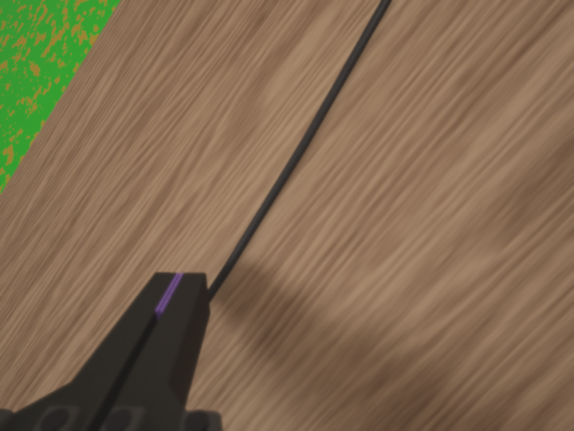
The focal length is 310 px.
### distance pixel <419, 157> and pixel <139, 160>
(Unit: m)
0.145 m.

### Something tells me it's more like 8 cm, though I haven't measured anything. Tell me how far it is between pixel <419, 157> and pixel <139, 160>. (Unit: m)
0.145 m.

